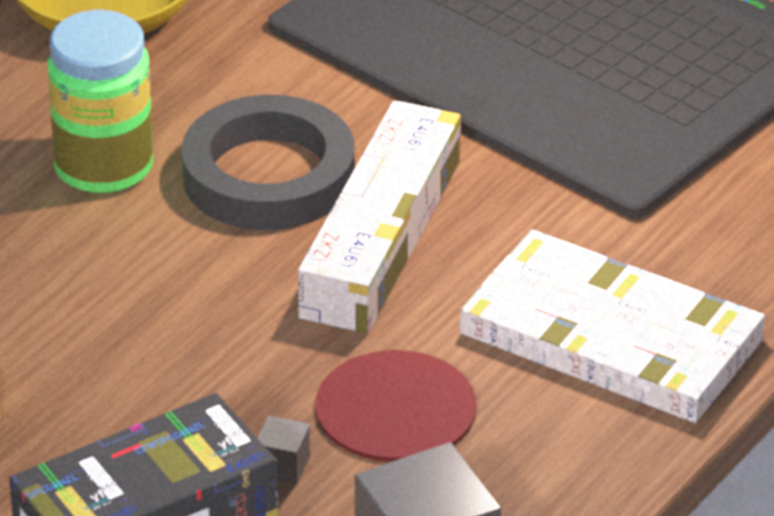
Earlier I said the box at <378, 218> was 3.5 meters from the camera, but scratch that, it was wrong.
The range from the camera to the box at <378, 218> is 2.55 meters.
